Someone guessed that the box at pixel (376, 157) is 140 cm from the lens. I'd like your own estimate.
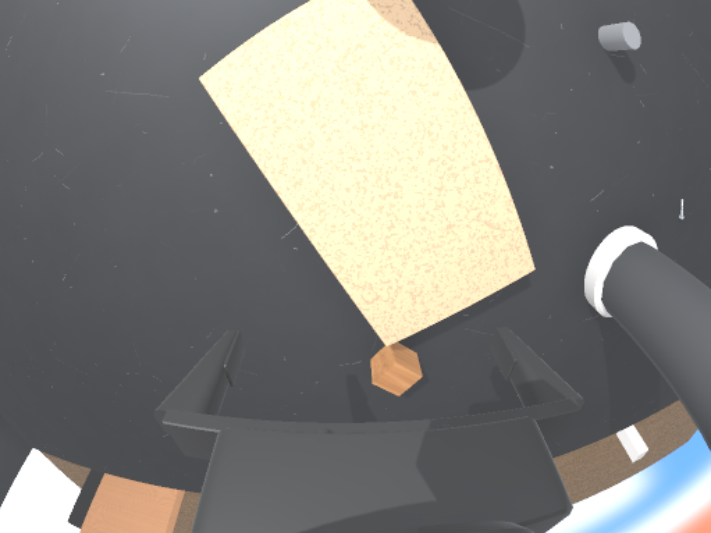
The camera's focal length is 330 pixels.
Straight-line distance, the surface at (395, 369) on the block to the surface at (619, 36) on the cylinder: 30.7 cm.
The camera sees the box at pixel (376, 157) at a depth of 17.6 cm.
